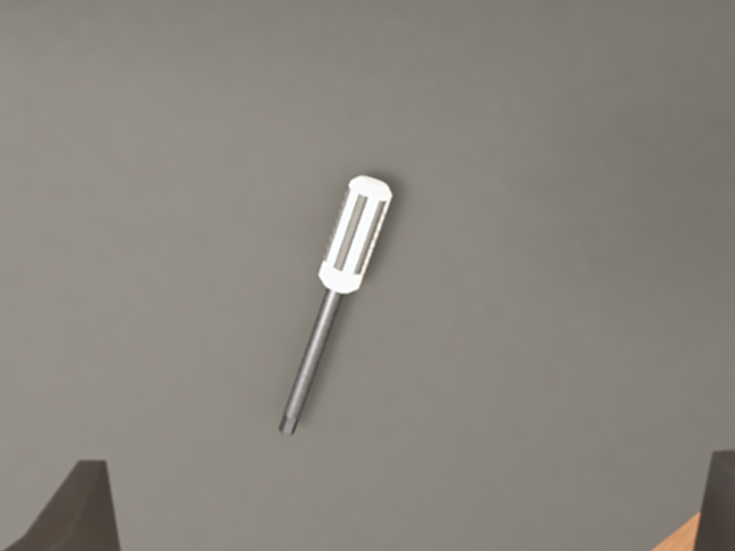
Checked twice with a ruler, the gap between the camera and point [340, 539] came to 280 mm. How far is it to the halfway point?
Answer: 140 mm.
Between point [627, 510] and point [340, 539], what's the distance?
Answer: 114 mm.
